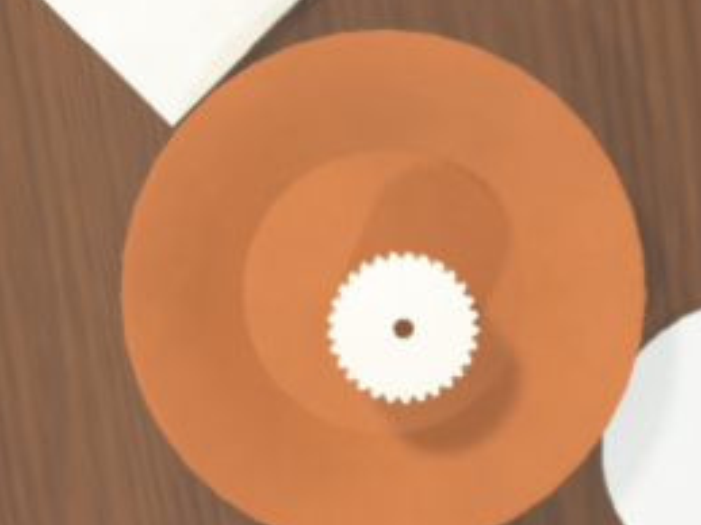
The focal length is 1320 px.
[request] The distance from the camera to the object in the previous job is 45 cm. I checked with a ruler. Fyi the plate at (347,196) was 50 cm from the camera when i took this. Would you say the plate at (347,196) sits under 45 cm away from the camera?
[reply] no
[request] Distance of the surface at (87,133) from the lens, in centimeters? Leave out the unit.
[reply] 51
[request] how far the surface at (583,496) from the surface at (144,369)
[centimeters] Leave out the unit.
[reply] 18
